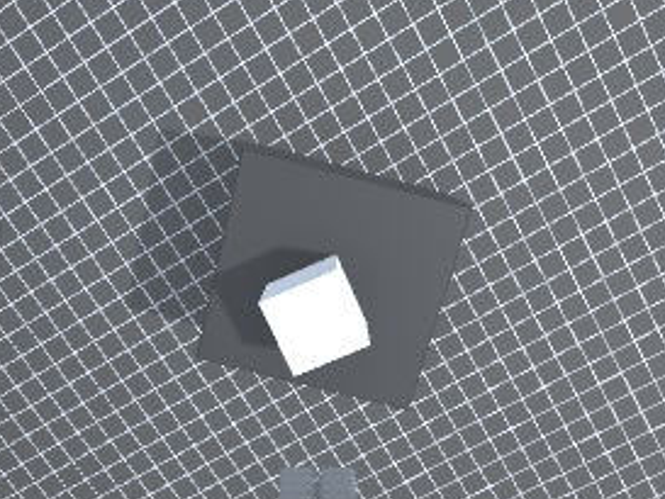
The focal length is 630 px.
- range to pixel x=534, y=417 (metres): 0.284
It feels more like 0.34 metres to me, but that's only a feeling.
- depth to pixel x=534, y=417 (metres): 0.284
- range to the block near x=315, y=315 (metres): 0.193
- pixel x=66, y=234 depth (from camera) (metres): 0.269
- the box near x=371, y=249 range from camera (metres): 0.216
